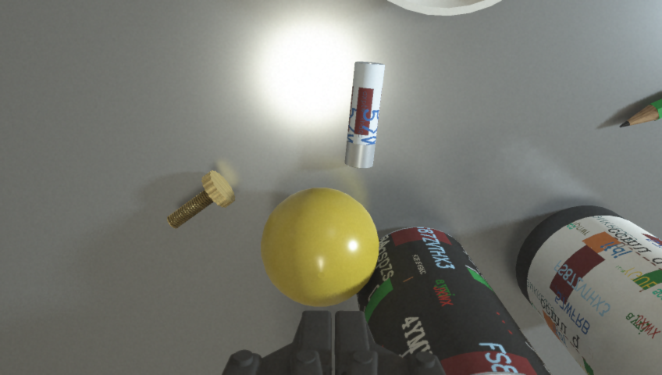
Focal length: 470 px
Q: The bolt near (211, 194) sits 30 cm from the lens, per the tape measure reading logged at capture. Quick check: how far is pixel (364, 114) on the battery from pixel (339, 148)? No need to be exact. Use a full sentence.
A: Pixel (364, 114) on the battery and pixel (339, 148) are 4 cm apart.
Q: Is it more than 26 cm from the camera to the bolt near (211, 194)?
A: yes
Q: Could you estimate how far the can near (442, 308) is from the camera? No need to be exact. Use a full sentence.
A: The z-distance from the camera to the can near (442, 308) is 24 cm.
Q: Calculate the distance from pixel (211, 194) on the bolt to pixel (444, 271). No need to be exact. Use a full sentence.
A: The 3D distance between pixel (211, 194) on the bolt and pixel (444, 271) comes to 15 cm.
